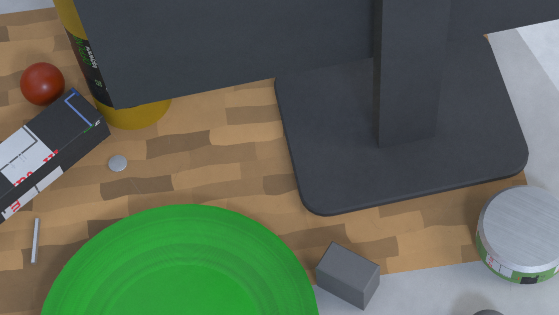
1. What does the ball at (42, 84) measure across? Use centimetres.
about 4 centimeters
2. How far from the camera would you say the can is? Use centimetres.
about 94 centimeters
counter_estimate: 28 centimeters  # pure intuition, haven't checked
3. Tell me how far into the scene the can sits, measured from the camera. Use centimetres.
about 94 centimeters
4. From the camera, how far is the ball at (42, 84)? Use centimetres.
about 103 centimeters
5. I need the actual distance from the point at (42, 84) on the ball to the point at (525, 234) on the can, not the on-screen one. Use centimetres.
about 47 centimeters
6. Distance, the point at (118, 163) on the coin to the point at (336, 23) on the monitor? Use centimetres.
about 28 centimeters
